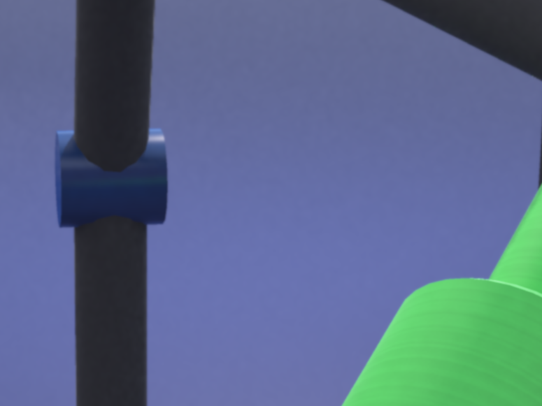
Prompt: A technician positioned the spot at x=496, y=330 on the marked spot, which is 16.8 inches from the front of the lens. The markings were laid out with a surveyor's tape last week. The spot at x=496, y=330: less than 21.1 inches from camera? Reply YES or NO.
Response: YES

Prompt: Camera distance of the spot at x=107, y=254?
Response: The range from the camera to the spot at x=107, y=254 is 32.6 inches.

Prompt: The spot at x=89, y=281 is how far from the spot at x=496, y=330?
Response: The 3D distance between the spot at x=496, y=330 and the spot at x=89, y=281 comes to 17.2 inches.

